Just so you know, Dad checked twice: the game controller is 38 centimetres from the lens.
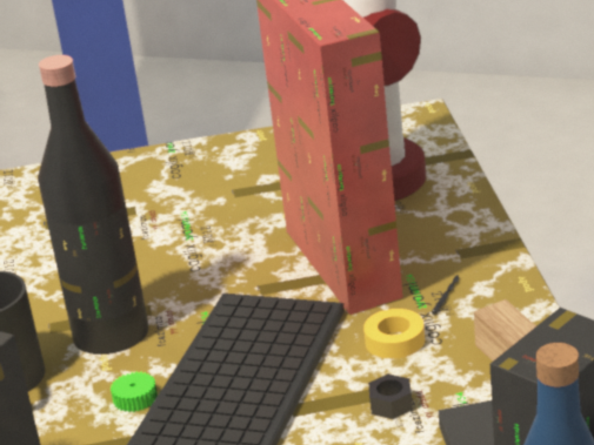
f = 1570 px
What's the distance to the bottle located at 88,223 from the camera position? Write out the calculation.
Physical size: about 7.4 cm
Endpoints: (45, 212), (123, 196)
Size in the image = sqrt((123 - 45)^2 + (212 - 196)^2) = 80 px
Depth = focal length * physical size / size in the image = 1570 * 7.4 / 80 = 145.2 cm
